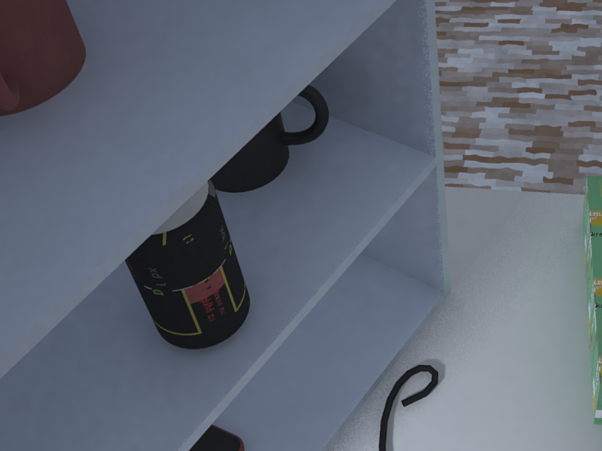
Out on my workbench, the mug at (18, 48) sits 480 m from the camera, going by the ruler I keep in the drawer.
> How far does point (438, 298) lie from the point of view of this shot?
773mm
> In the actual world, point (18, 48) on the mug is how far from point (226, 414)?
366mm
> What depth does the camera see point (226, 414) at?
728mm
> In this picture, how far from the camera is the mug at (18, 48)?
Roughly 475mm. The 480 m figure must have the wrong number or unit.
